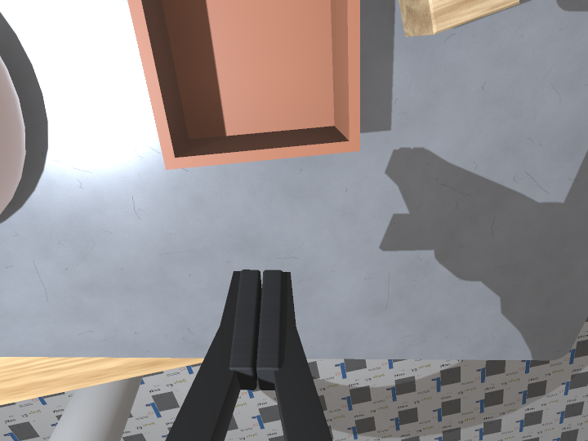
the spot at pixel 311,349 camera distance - 35.7 cm
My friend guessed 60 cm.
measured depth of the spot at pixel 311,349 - 35.7 cm
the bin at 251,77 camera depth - 25 cm
